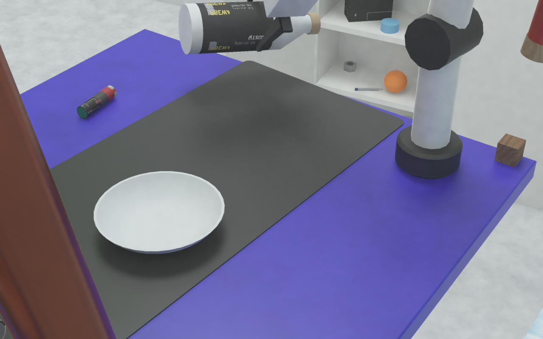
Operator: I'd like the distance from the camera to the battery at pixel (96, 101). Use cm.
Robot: 110.6 centimetres
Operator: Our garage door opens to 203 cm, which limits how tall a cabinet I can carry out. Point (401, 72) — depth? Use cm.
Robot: 253.3 centimetres
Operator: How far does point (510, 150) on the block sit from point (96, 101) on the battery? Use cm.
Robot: 54.1 centimetres
